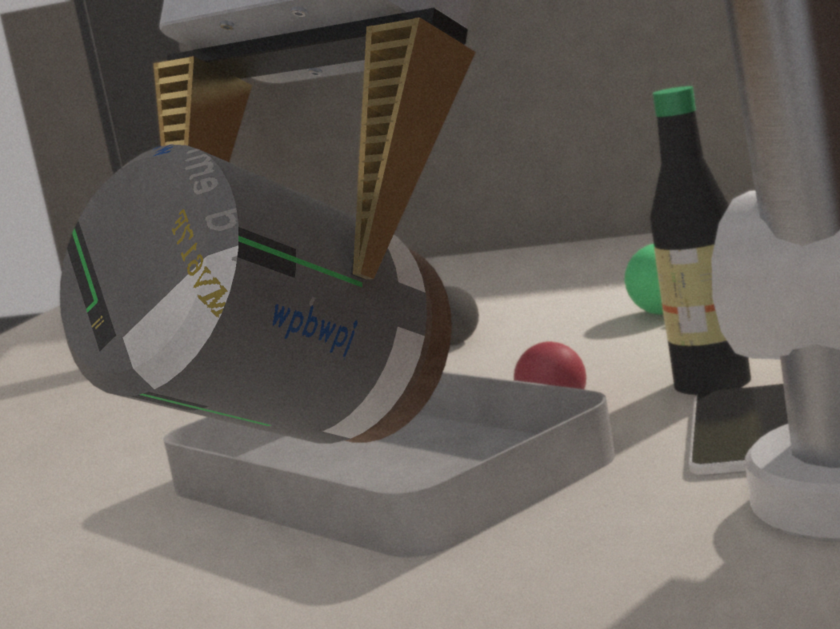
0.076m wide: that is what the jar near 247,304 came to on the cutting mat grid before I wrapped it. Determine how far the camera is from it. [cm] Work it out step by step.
Real span = 7.6 cm (your figure)
Edge pixels: (227, 421), (286, 187)
Span in the image = sqrt((286 - 227)^2 + (421 - 187)^2) = 241 px
Focal length ≈ 1450 px
Depth = focal length * real span / span in the image = 1450 * 7.6 / 241 = 45.7 cm
